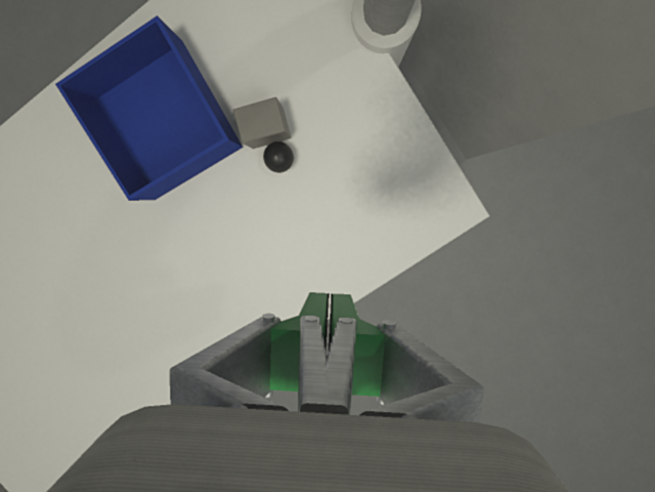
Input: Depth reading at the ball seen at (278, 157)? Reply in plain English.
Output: About 43.3 centimetres from the camera.
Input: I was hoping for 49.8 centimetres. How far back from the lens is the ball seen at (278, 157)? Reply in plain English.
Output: Roughly 43.3 centimetres from the viewpoint.
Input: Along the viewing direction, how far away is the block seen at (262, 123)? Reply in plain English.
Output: 41.5 centimetres from the camera.
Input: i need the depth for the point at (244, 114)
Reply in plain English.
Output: The depth is 41.4 centimetres.
